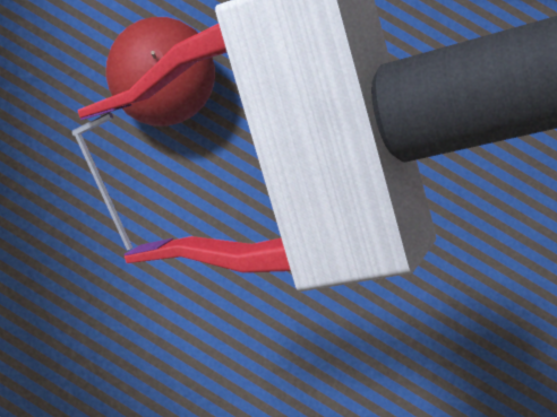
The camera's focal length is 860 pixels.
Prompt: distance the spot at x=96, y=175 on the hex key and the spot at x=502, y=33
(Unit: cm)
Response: Estimated: 20 cm.

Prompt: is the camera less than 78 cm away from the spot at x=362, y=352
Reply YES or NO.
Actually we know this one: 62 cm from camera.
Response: YES

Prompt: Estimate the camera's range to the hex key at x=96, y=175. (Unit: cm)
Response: 40 cm.

